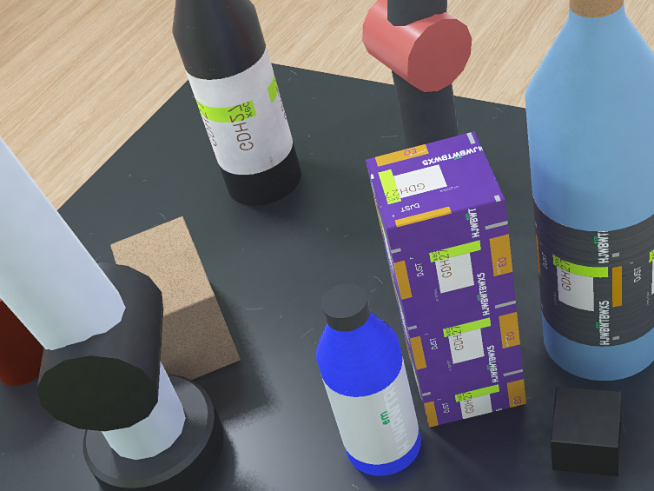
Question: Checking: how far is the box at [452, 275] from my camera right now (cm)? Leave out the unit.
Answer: 64.9

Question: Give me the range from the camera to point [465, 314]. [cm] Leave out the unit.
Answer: 67.5

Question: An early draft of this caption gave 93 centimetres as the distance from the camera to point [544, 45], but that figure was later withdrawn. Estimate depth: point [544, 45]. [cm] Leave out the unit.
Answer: 217

